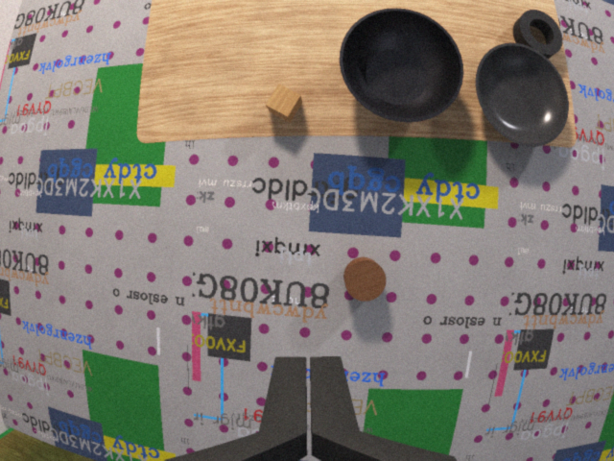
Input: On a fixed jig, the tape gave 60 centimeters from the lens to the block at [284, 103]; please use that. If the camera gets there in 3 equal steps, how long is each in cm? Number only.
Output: 20
